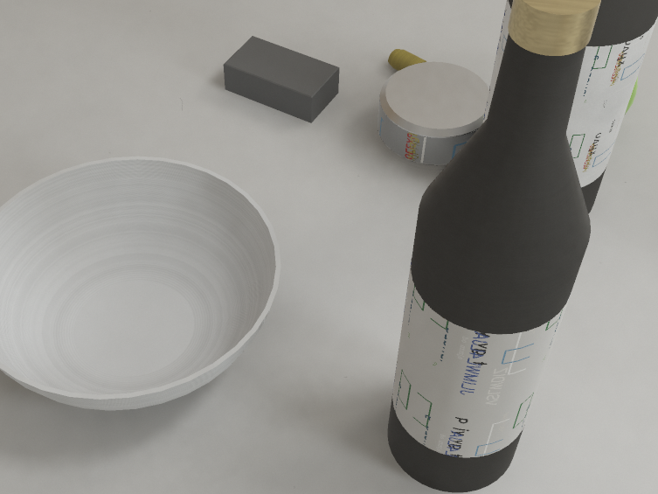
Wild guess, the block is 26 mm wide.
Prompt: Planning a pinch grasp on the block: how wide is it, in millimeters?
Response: 49

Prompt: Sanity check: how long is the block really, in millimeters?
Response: 87

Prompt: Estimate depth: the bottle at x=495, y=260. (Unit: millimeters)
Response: 411

